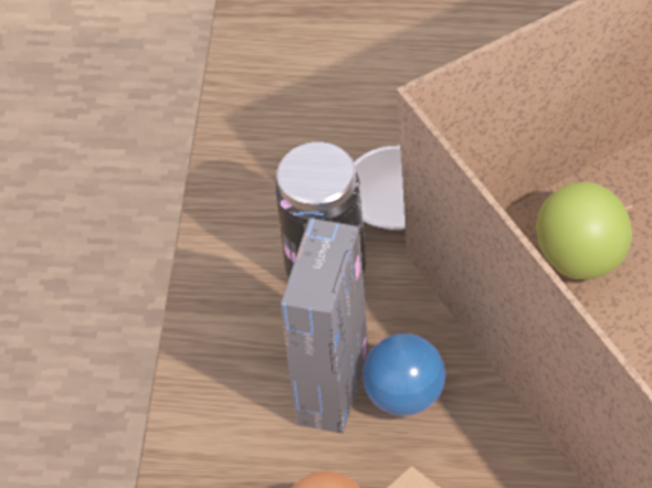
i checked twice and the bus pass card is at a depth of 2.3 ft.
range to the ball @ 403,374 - 6.7 ft
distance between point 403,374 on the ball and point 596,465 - 0.6 ft
